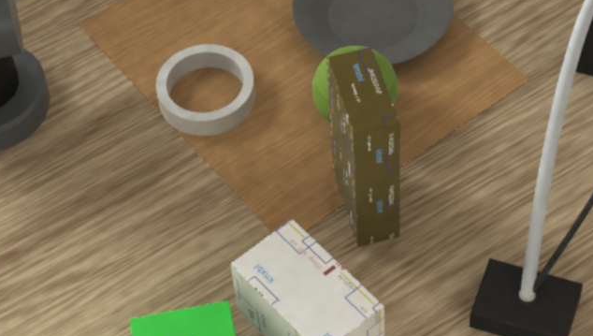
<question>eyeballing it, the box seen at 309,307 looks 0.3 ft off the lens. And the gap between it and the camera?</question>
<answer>4.3 ft</answer>
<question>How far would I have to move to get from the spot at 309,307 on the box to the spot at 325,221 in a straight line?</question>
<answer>0.5 ft</answer>
